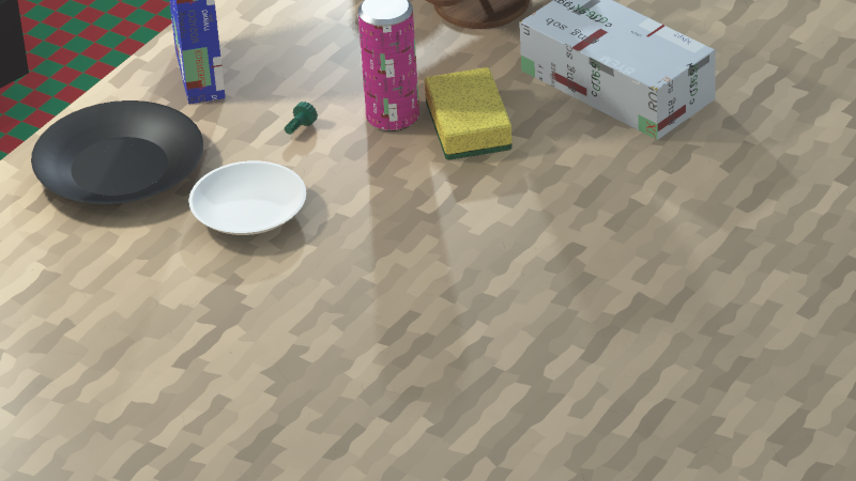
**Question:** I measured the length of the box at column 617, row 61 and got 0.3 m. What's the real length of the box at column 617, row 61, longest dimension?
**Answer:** 0.3 m.

